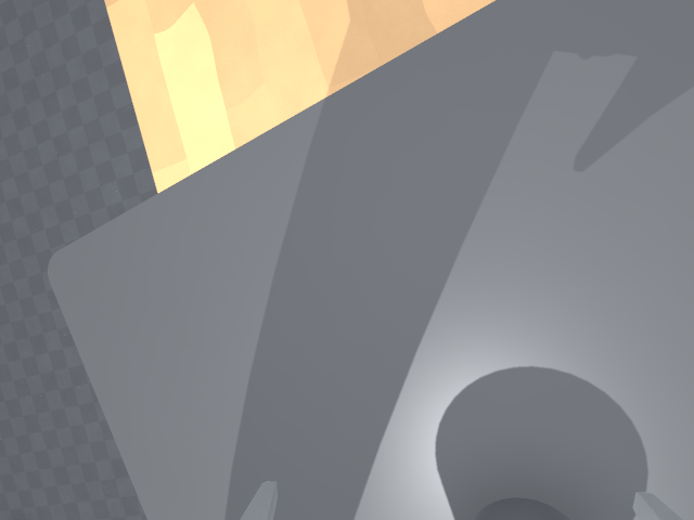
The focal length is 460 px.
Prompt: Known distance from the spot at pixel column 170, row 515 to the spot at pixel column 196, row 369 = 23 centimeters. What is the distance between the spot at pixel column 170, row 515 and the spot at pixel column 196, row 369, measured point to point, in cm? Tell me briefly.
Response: Straight line: 23 cm.

